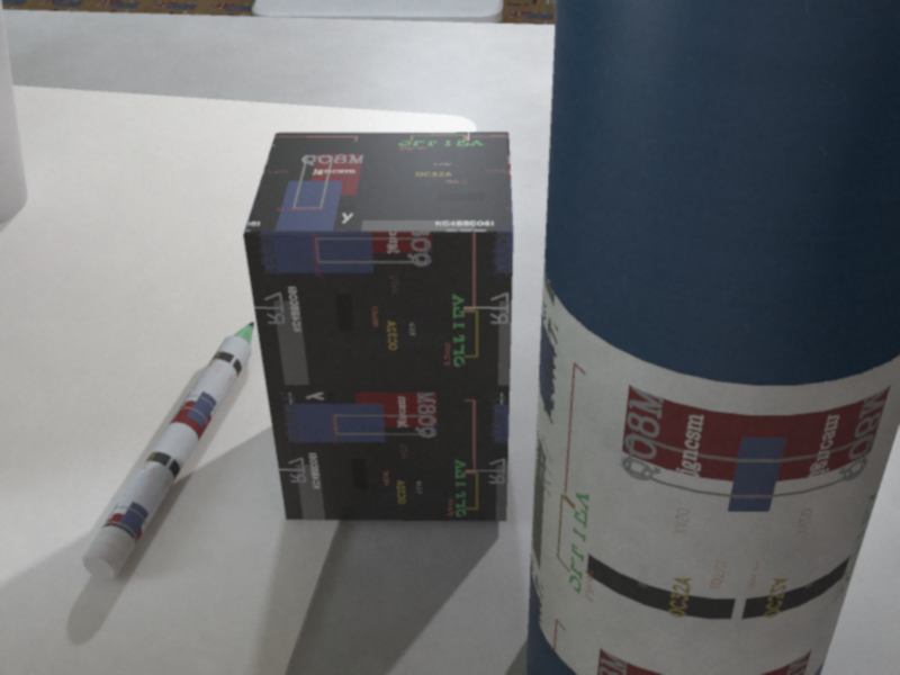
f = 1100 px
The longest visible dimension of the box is 0.14 m.
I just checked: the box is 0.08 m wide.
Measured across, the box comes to 0.08 m.
